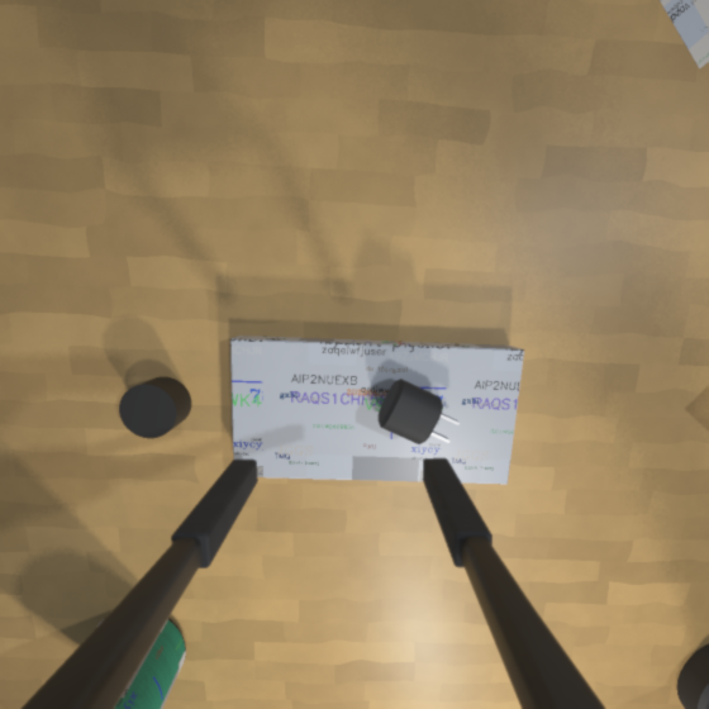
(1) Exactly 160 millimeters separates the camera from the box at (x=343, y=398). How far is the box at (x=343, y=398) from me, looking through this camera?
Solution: 160 millimeters
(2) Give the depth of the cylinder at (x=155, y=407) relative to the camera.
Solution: 158 millimeters
